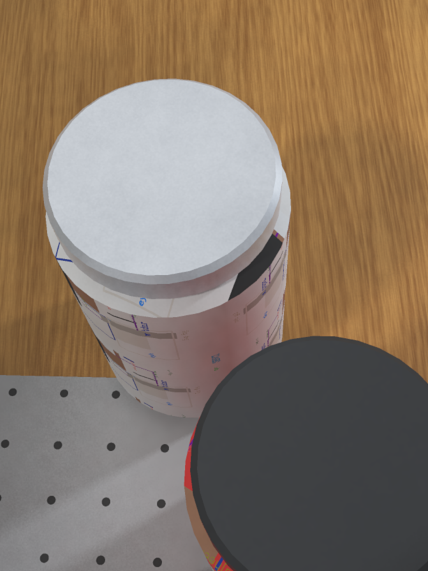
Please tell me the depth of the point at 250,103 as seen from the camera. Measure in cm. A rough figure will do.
44
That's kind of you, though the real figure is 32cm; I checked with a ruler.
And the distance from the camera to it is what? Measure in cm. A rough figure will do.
32
